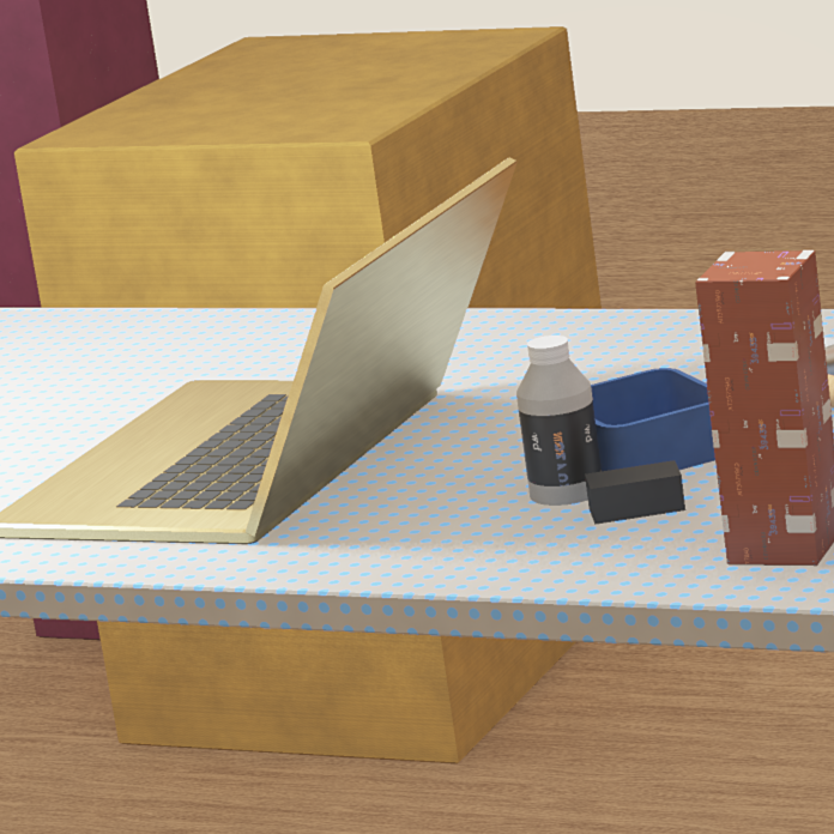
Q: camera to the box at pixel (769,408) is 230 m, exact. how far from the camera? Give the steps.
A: 230 m can't be right, so I'll go by the picture.
Physical span ≈ 8.6 cm
Endpoints: (711, 415), (830, 402)
Span in pixels = sqrt((830 - 711)^2 + (415 - 402)^2) = 120 px
Focal length ≈ 3310 px
Depth = focal length * physical span / span in pixels = 3310 * 8.6 / 120 = 237.2 cm
